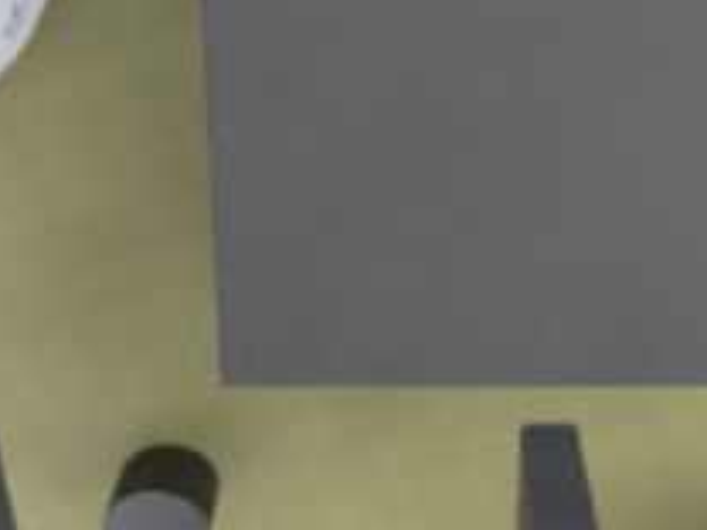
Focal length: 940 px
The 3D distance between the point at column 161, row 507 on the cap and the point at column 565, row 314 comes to 7.6 cm.
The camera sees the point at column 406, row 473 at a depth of 17.3 cm.
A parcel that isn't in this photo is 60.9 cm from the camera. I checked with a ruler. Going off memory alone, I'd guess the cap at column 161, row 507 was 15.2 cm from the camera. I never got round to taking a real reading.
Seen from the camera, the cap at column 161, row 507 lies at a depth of 16.2 cm.
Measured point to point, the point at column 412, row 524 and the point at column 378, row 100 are 9.5 cm apart.
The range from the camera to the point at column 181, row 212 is 14.8 cm.
